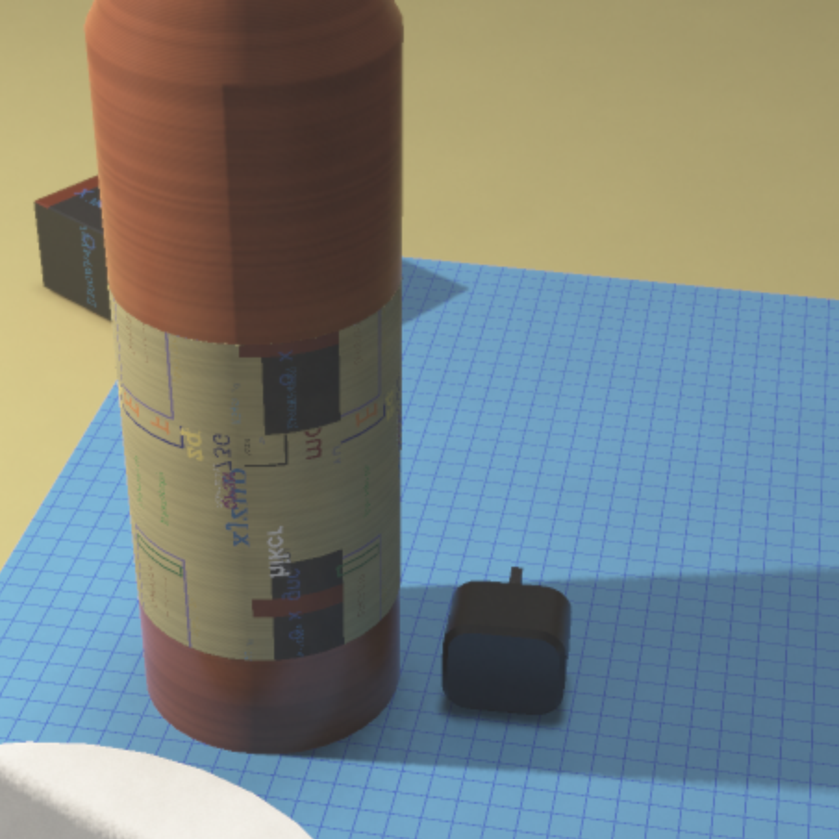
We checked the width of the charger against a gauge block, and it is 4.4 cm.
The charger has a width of 4.4 cm.
